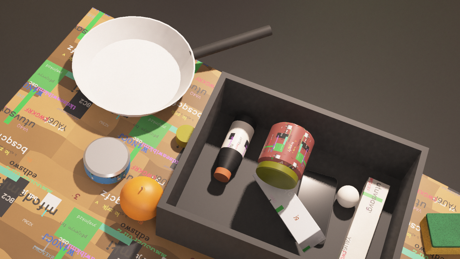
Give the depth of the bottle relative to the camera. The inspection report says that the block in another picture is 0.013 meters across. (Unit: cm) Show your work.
Actual size ≈ 13.8 cm
Edge pixels: (219, 180), (248, 116)
Size in pixels = √((248 − 219)² + (180 − 116)²) = 70 px
Focal length ≈ 720 px
Depth = focal length × actual size / size in pixels = 720 × 13.8 / 70 = 141.9 cm
